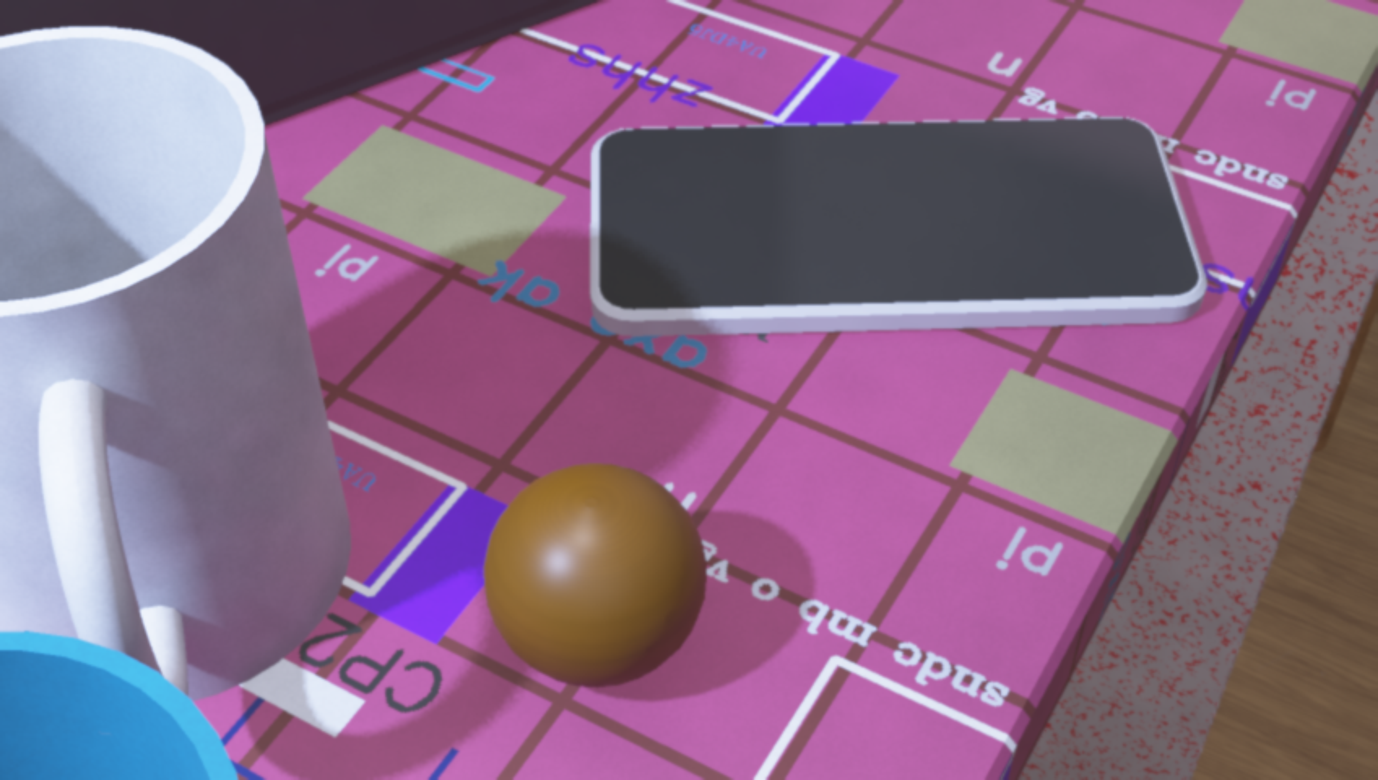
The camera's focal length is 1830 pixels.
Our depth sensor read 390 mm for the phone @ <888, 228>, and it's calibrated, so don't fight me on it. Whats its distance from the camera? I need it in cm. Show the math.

Depth = 39.0 cm (your figure)
No estimate is needed, so the answer is 39.0 cm.
